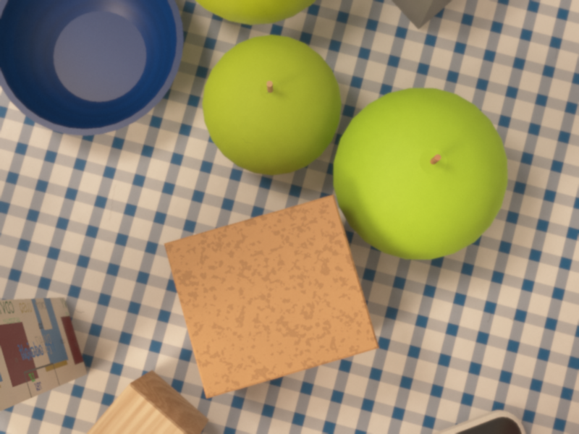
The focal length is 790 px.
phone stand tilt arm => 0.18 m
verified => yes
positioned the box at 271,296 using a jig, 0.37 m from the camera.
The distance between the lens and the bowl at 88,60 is 0.46 m.
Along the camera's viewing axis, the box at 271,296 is 0.37 m out.
